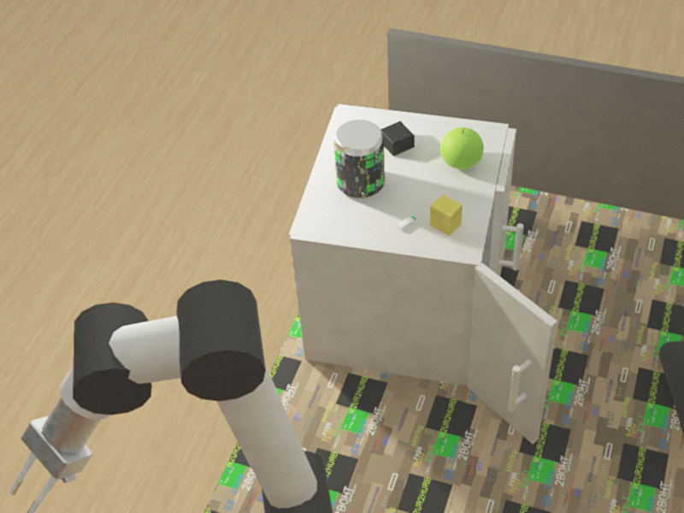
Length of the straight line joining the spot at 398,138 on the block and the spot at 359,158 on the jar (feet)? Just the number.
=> 0.5
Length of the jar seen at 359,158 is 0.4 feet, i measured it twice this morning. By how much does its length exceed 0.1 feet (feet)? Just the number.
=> 0.3
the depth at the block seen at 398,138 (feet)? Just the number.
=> 5.7
